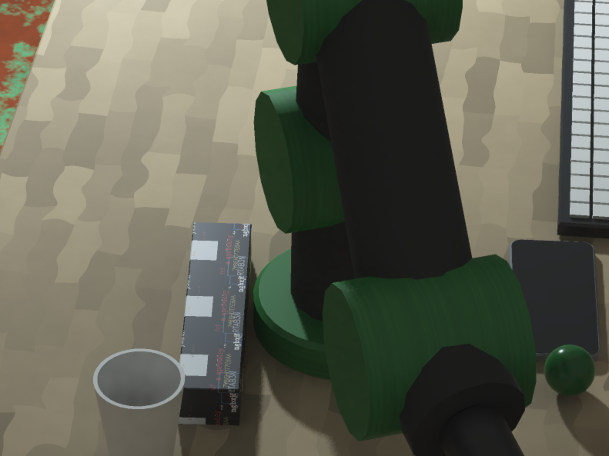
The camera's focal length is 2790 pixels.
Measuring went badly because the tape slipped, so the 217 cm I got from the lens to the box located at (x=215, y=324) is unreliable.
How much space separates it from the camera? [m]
roughly 2.16m

